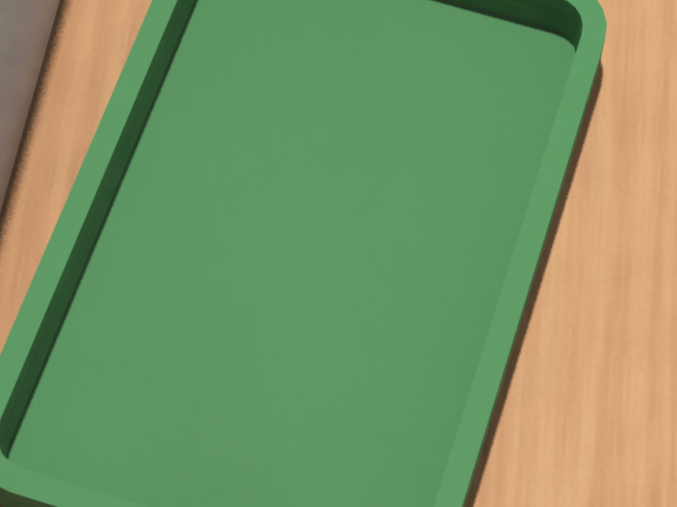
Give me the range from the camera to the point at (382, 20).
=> Roughly 45.9 centimetres
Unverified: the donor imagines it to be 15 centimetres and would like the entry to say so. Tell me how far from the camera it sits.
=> Roughly 45.9 centimetres
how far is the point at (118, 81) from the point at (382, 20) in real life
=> Roughly 6.5 centimetres
